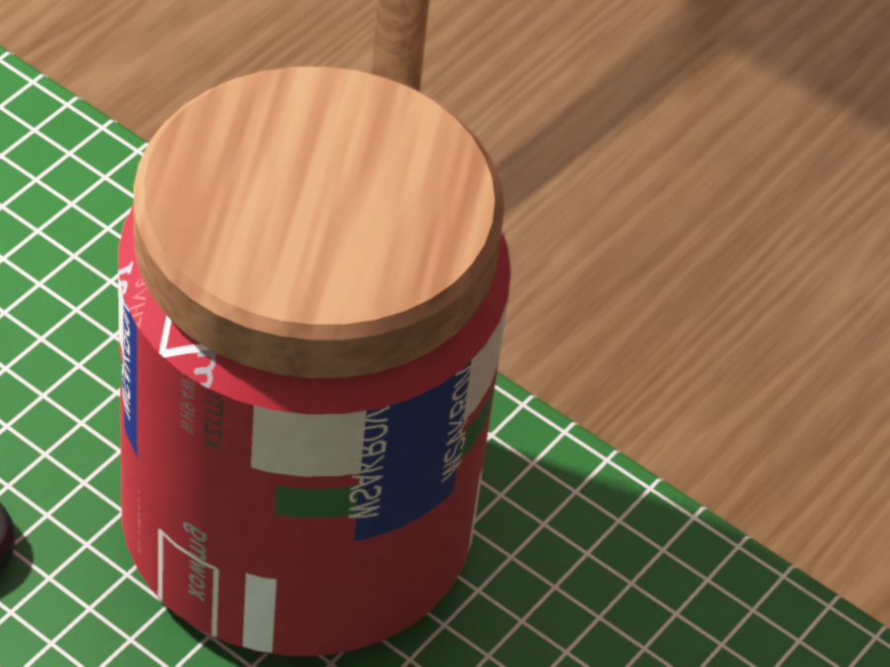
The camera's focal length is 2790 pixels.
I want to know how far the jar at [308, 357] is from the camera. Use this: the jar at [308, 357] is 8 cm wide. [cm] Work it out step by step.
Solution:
Actual span = 8.0 cm (given)
Endpoints: (120, 361), (498, 361)
Span in pixels = 498 - 120 = 378 px
Distance = focal length * actual span / span in pixels = 2790 * 8.0 / 378 = 59.0 cm
